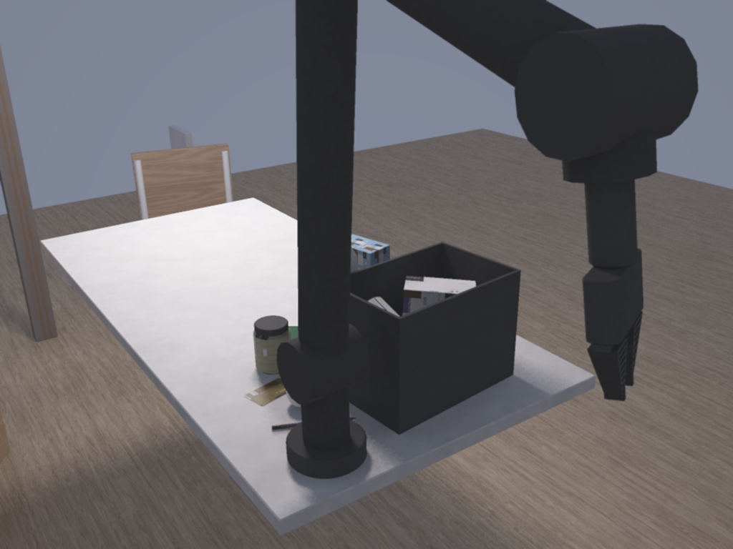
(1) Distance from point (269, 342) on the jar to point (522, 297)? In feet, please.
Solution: 8.5
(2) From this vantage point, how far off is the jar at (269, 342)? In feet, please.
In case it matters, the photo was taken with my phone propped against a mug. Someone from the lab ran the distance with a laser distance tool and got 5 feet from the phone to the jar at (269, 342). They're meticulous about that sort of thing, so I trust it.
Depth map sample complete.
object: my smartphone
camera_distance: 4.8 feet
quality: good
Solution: 5
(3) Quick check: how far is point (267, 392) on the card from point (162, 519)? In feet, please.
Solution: 4.1
